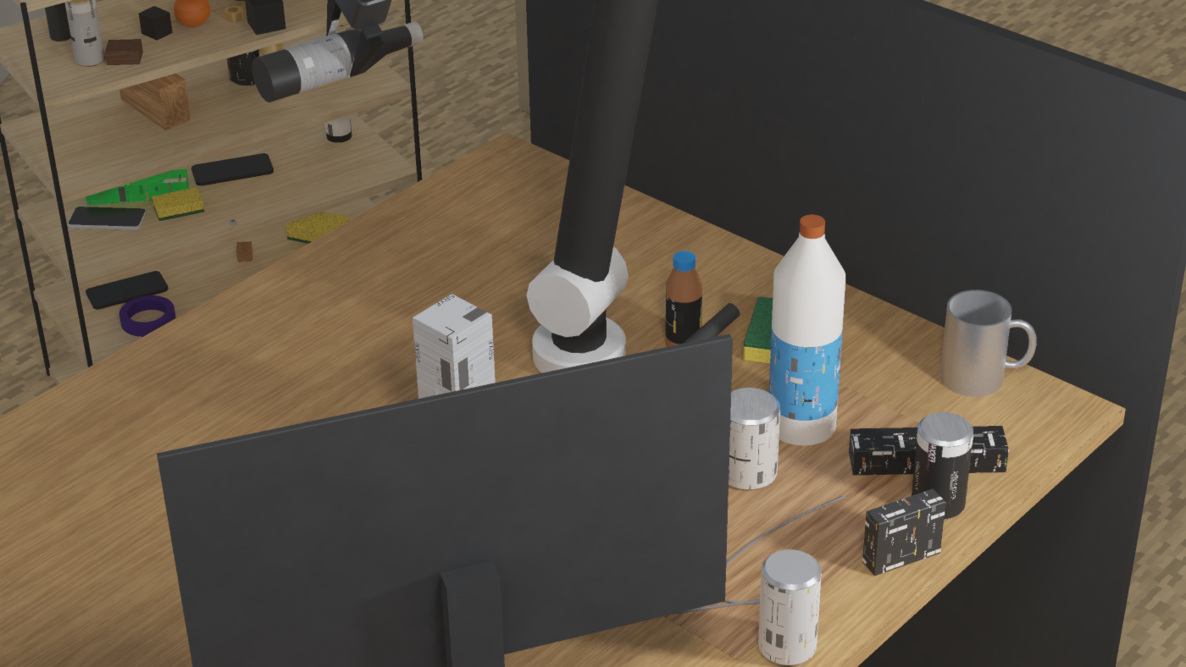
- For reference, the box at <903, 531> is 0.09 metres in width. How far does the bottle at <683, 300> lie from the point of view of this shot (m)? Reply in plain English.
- Along the camera's viewing axis, the bottle at <683, 300> is 2.55 metres out.
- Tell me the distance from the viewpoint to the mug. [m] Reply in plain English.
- The mug has a depth from the camera of 2.47 metres.
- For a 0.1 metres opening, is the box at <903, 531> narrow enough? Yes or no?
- yes
